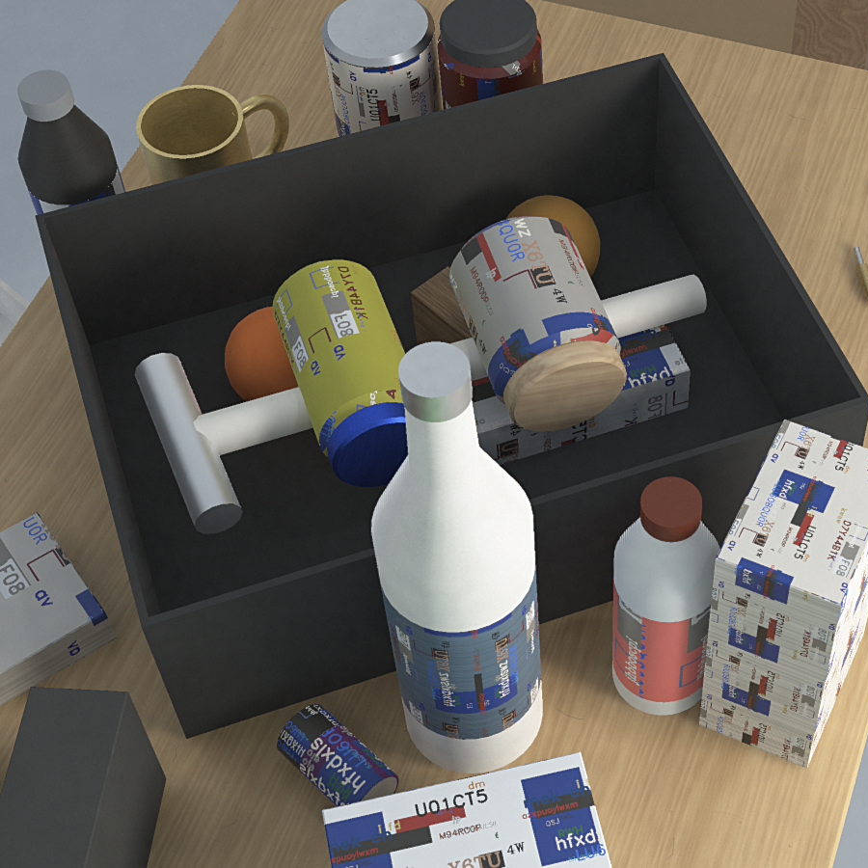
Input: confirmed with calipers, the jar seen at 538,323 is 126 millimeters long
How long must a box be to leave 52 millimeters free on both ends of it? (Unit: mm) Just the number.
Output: 230
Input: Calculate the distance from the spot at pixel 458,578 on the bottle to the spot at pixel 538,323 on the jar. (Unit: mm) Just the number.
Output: 227
